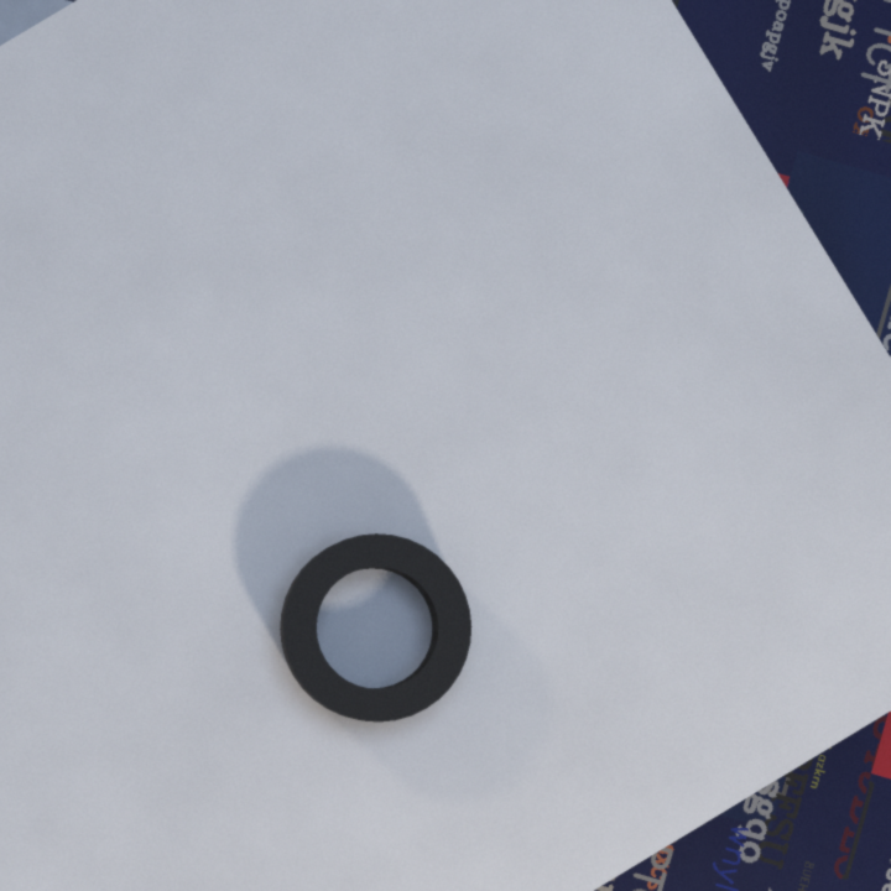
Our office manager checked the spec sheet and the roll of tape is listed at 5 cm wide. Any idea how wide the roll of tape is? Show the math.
Physical size: about 5.0 cm (from the question)
There's nothing to calculate: the width is 5.0 cm.
